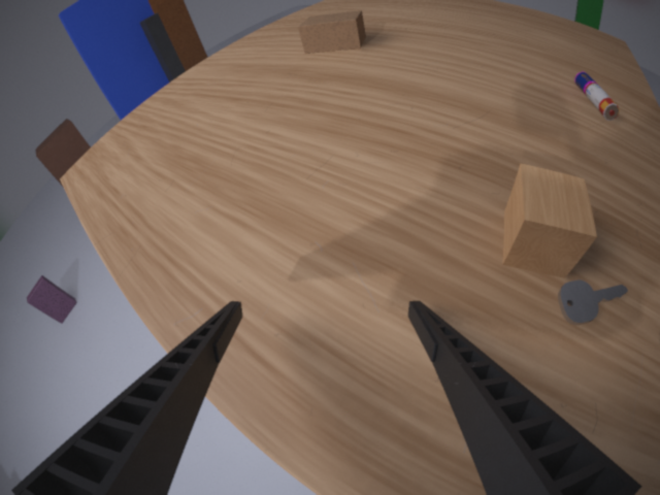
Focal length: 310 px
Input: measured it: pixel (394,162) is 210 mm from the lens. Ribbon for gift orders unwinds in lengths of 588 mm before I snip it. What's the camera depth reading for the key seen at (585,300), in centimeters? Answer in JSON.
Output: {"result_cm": 12.3}
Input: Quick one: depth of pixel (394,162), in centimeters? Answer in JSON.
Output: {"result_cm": 21}
